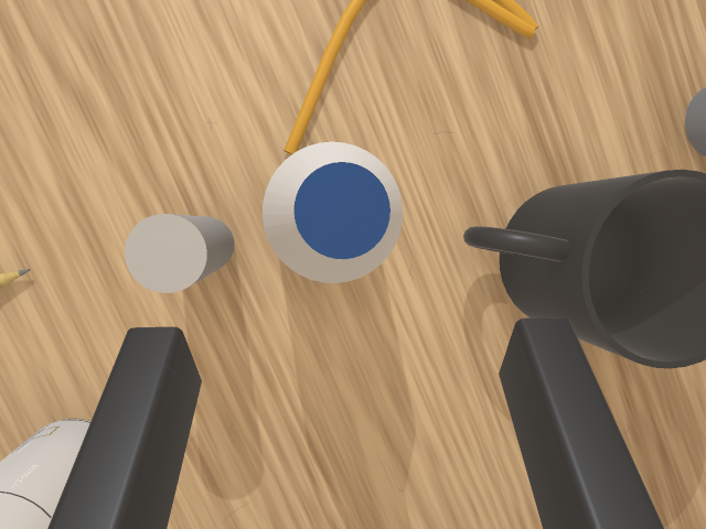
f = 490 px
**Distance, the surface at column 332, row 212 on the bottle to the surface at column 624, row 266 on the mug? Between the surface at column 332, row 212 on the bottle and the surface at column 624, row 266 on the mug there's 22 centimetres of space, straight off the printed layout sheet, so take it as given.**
22 centimetres.

